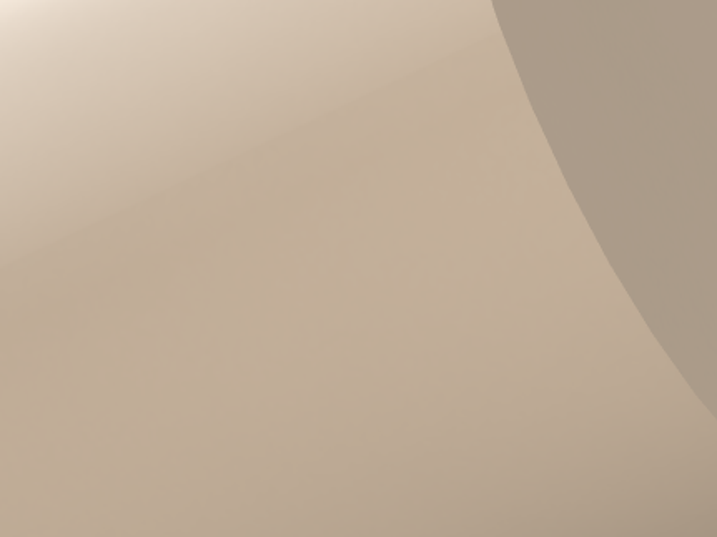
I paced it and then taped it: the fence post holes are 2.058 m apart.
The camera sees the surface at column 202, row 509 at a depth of 0.409 m.
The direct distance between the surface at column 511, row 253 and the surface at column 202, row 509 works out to 0.034 m.
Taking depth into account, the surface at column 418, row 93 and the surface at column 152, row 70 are 0.023 m apart.
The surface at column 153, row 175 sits 0.404 m from the camera.
